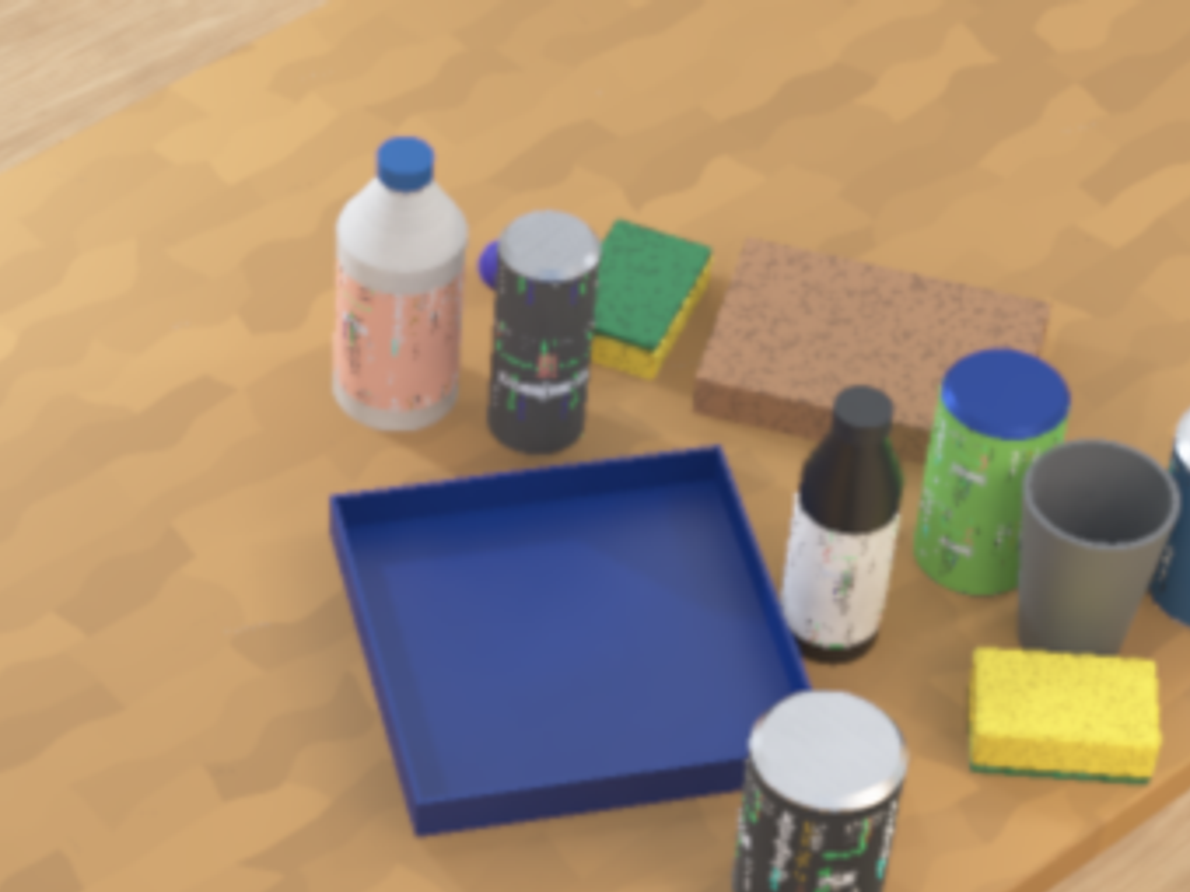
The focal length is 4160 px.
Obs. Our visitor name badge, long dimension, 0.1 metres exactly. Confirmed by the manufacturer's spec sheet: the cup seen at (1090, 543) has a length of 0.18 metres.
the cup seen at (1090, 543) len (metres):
0.18
